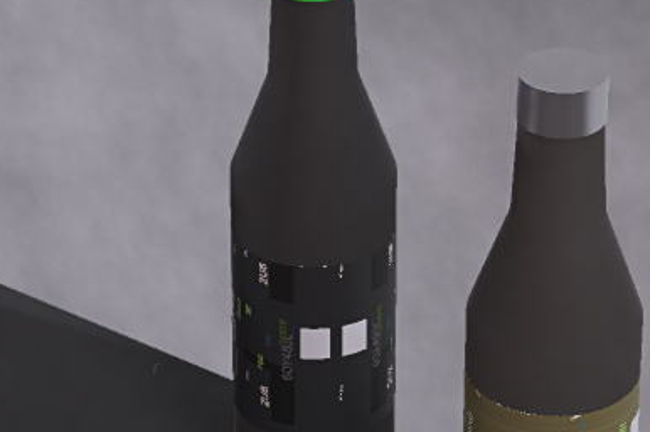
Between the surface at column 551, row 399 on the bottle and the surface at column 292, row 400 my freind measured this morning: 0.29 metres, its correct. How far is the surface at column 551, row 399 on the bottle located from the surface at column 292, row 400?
The distance from the surface at column 551, row 399 on the bottle to the surface at column 292, row 400 is 0.29 metres.
